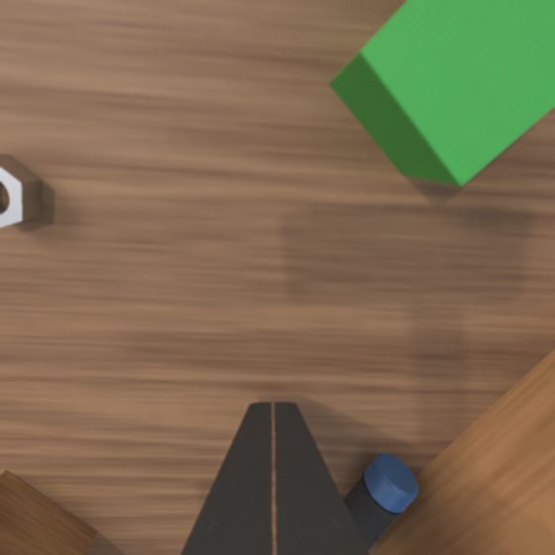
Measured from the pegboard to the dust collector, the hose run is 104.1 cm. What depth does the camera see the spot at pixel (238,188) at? 9 cm
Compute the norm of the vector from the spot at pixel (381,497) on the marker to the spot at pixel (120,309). 10.6 cm
